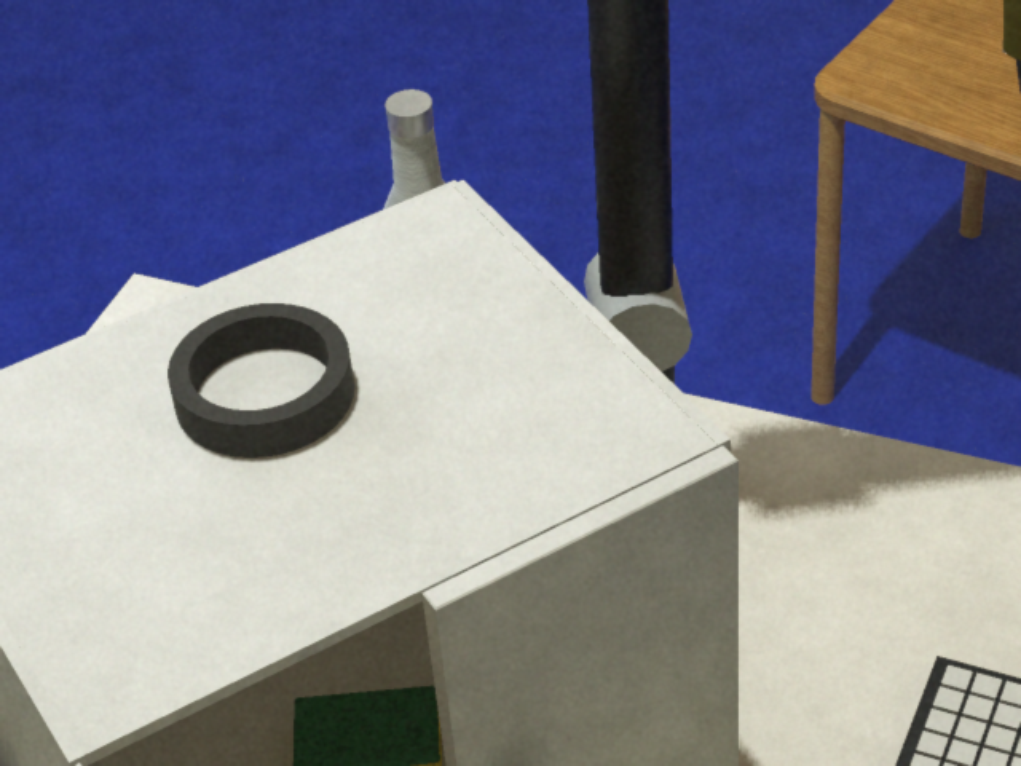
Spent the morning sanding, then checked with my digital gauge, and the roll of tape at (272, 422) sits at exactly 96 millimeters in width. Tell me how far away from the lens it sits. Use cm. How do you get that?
Real size ≈ 9.6 cm (from the question)
Endpoints: (172, 395), (349, 365)
Size in pixels = √((349 - 172)² + (395 - 365)²) = 180 px
Focal length ≈ 2220 px
Depth = focal length · real size / size in pixels = 2220 · 9.6 / 180 = 118.4 cm
